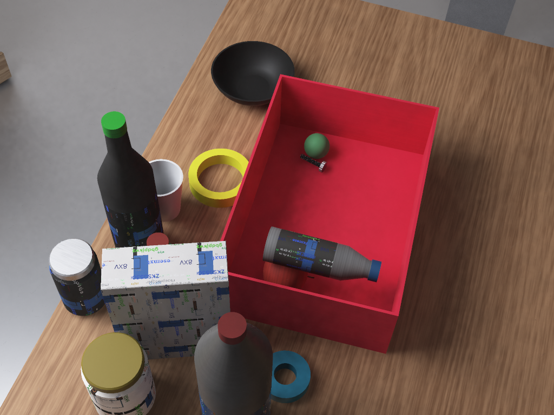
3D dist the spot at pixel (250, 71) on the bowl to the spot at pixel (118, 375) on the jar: 66.7 cm.
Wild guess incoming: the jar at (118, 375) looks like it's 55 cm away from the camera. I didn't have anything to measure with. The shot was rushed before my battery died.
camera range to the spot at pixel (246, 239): 124.8 cm.
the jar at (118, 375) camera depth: 98.8 cm.
